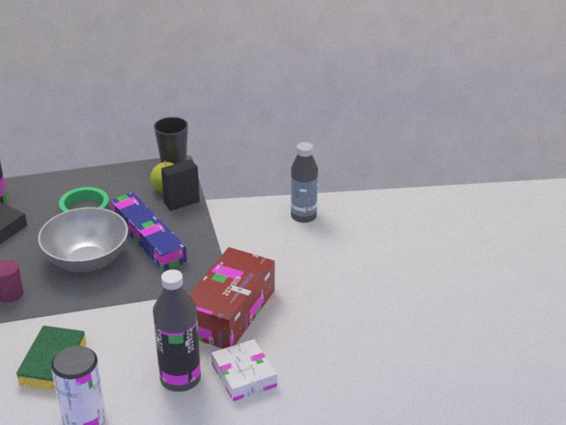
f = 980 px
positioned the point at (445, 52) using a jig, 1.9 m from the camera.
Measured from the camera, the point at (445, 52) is 1.9 m away.
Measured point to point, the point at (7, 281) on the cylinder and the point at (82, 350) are 0.3 m apart.
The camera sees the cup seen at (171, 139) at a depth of 1.7 m.
